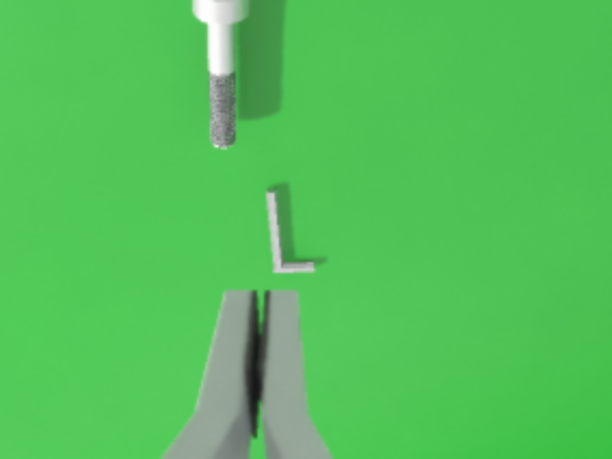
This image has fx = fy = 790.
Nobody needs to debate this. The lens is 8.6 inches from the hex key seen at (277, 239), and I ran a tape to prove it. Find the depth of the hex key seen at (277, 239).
8.6 inches
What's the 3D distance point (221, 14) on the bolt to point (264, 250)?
3.2 inches
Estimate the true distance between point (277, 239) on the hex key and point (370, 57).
2.4 inches
